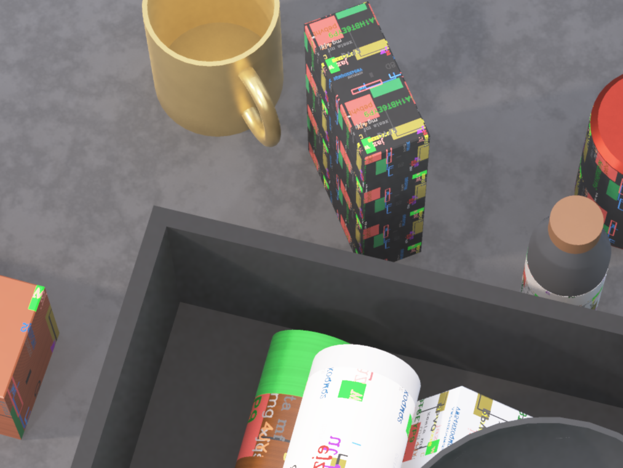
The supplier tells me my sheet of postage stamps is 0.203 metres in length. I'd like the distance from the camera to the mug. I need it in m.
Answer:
Around 1.48 m
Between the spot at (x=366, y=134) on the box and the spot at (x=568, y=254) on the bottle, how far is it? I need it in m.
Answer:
Around 0.13 m
